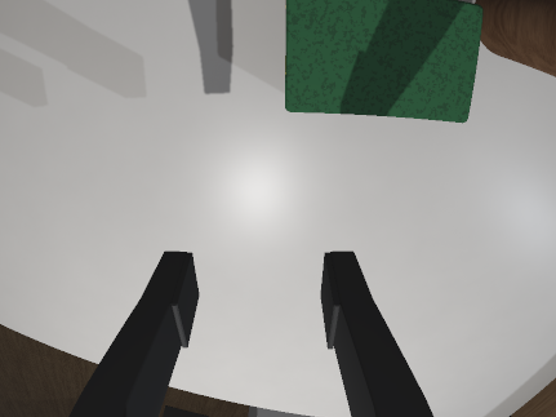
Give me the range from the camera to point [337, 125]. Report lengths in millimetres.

216mm.

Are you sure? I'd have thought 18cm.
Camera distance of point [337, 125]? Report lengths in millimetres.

216mm.

